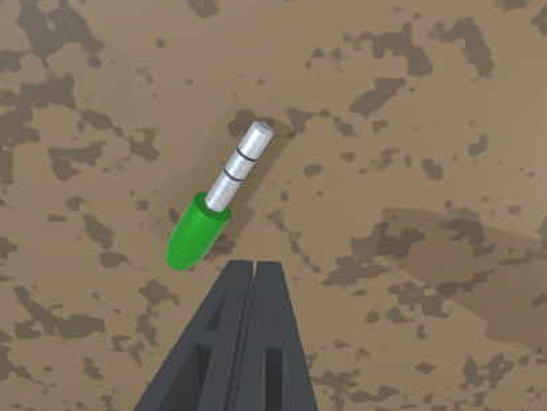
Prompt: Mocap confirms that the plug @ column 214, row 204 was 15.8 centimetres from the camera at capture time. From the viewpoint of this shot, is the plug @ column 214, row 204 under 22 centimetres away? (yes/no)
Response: yes

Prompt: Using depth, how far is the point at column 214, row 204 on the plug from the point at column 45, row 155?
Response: 5.2 centimetres

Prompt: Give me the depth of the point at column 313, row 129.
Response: 15.4 centimetres

